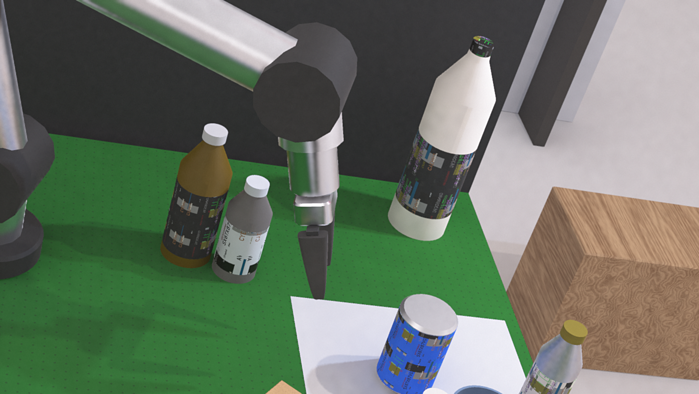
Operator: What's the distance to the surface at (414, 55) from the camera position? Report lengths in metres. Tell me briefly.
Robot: The surface at (414, 55) sits about 1.82 meters away.
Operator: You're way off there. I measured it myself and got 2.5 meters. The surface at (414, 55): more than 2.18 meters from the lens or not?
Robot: Yes.
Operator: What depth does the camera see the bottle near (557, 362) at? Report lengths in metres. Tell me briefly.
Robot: That's 2.02 meters.
